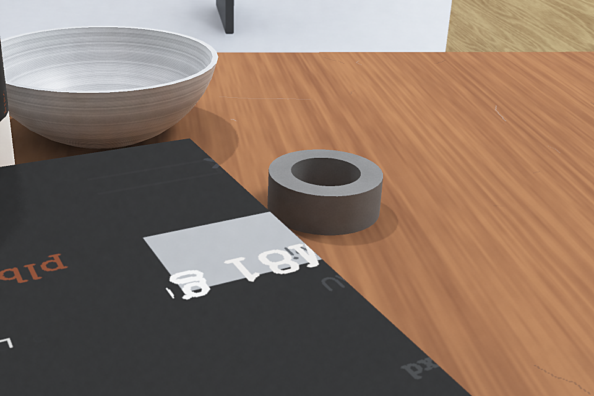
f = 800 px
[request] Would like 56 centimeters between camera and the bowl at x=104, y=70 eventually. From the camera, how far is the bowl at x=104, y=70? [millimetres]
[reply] 488
